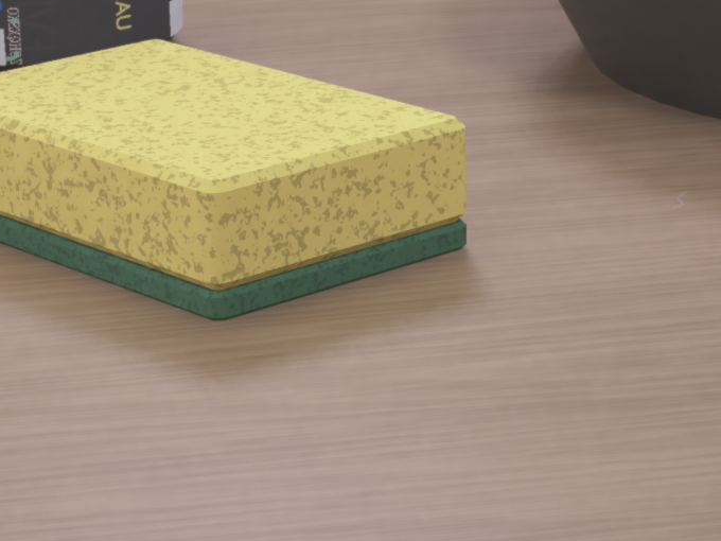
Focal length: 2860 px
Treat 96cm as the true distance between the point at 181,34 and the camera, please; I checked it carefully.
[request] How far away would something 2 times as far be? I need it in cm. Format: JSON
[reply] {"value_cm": 192}
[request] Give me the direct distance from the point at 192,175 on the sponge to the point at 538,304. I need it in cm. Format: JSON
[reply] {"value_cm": 8.8}
